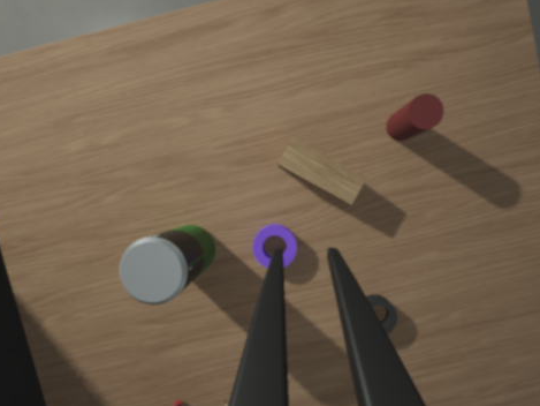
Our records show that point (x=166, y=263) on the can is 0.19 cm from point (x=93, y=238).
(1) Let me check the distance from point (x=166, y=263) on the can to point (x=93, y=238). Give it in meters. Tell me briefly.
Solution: I think there's been a mix-up: it looks like 0.192 m, not 0.19 cm.
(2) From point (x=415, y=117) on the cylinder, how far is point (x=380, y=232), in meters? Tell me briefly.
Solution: Looks like 0.153 m.
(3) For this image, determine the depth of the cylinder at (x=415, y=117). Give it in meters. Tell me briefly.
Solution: The cylinder at (x=415, y=117) sits about 0.316 m away.
